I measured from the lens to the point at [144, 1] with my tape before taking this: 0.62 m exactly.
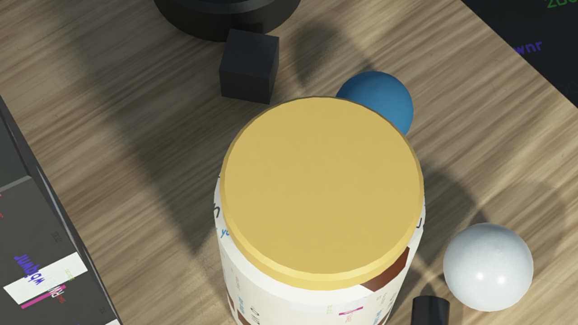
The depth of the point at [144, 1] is 0.62 m.
